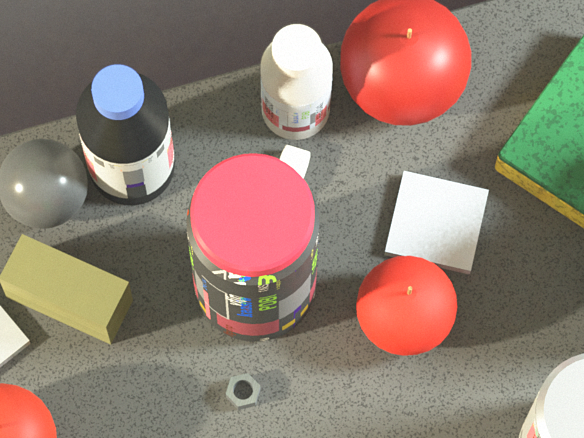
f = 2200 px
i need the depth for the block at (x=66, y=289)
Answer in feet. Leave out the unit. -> 4
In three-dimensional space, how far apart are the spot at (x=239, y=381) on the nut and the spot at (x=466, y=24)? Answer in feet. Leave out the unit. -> 1
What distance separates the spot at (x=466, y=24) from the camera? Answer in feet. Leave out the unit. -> 5
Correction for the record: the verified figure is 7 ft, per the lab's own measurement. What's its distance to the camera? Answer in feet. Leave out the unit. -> 7
